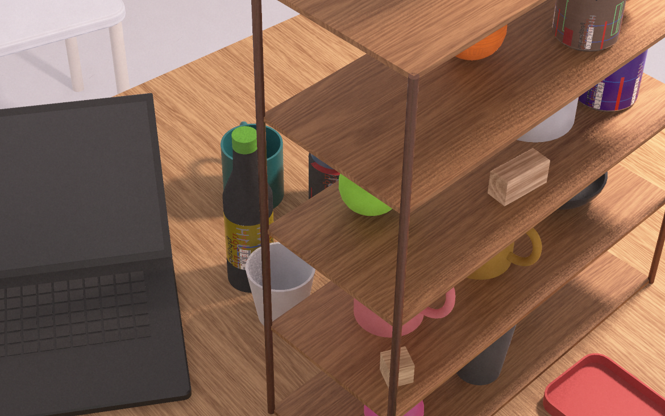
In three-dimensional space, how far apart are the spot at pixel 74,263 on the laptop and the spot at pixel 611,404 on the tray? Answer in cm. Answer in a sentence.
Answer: It's about 68 cm.
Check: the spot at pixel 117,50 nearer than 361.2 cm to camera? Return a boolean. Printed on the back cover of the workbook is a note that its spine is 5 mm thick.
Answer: True
